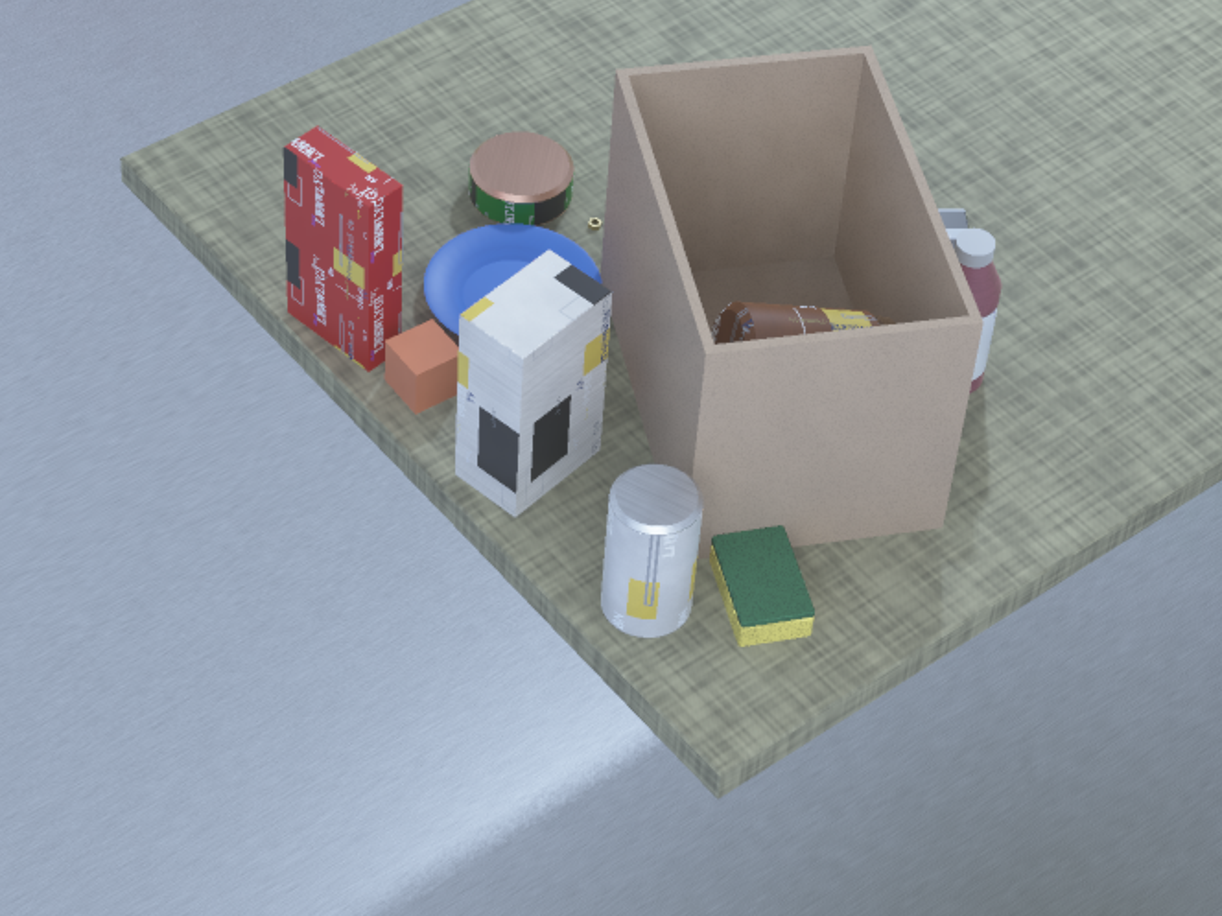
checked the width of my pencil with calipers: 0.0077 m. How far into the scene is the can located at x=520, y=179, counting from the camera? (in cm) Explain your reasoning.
Actual size ≈ 8.2 cm
Edges: (471, 173), (572, 182)
Apparent size = √((572 - 471)² + (182 - 173)²) = 101 px
Focal length ≈ 3120 px
Distance from the camera = focal length × actual size / apparent size = 3120 × 8.2 / 101 = 253.3 cm
